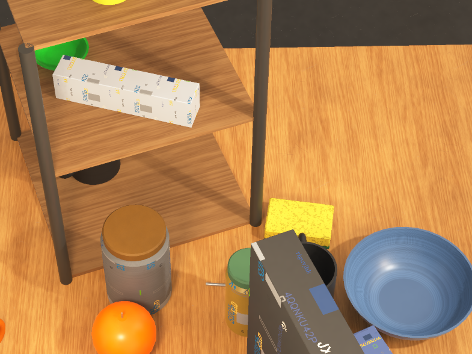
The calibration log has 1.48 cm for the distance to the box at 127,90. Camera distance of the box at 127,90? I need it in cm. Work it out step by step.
1.48 cm can't be right, so I'll go by the picture.
Actual span ≈ 19.2 cm
Edges: (52, 74), (199, 106)
Apparent span = sqrt((199 - 52)^2 + (106 - 74)^2) = 150 px
Focal length ≈ 1160 px
Depth = focal length * actual span / apparent span = 1160 * 19.2 / 150 = 148.5 cm
